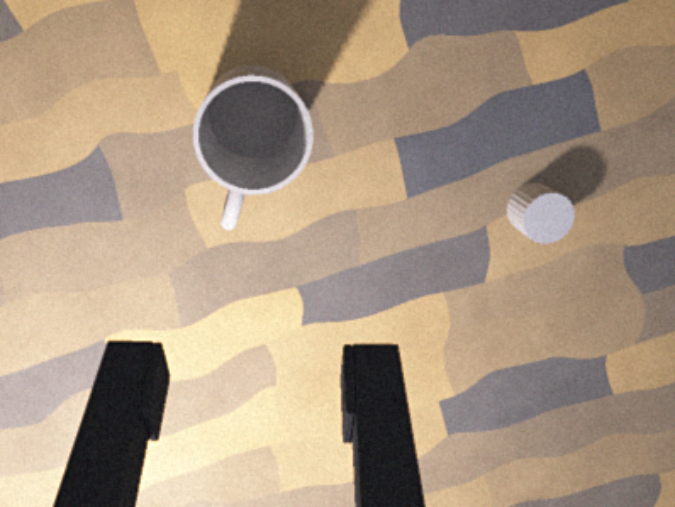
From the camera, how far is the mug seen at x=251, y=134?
454 millimeters
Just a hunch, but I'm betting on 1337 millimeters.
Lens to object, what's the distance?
454 millimeters
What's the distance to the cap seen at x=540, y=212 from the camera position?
477 millimeters
